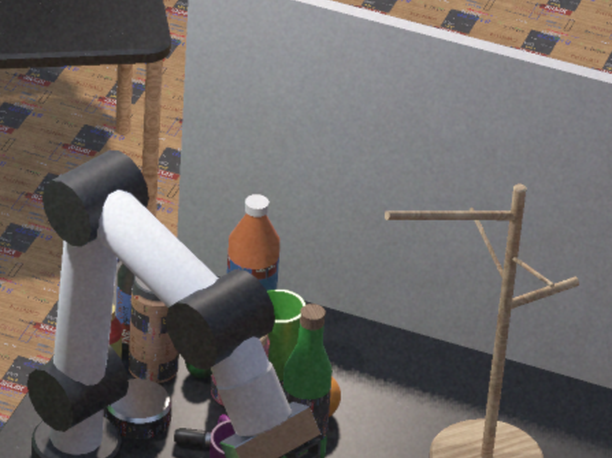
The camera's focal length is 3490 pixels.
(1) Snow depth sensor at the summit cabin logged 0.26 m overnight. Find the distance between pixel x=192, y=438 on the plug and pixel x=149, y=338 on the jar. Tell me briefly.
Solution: Looks like 0.15 m.
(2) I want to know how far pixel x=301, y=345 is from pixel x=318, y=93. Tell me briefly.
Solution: Looks like 0.55 m.
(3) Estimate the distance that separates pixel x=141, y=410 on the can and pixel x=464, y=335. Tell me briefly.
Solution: 0.64 m or so.
